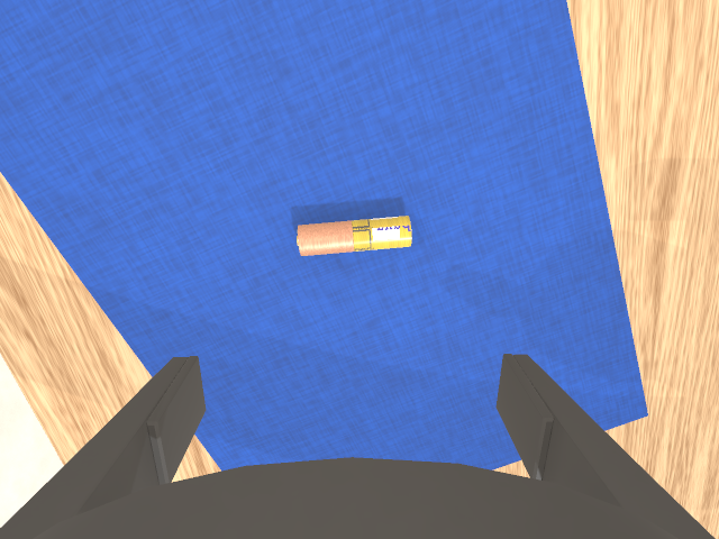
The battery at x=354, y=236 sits 9.7 in from the camera.
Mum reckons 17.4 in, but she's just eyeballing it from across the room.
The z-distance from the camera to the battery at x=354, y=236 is 9.7 in.
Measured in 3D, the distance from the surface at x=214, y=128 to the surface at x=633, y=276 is 10.9 in.
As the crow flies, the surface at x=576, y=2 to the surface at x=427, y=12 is 3.1 in.
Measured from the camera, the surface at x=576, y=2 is 8.9 in away.
